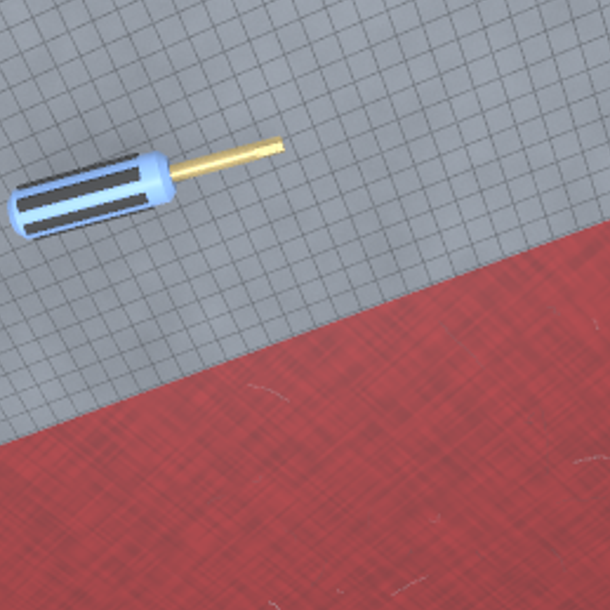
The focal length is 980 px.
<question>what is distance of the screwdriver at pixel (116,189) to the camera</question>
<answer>About 34.6 cm.</answer>
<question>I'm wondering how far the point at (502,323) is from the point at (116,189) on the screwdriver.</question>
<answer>About 16.5 cm.</answer>
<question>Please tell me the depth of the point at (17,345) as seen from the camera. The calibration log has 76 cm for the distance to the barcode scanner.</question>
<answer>About 39.2 cm.</answer>
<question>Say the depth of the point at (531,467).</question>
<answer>About 43.8 cm.</answer>
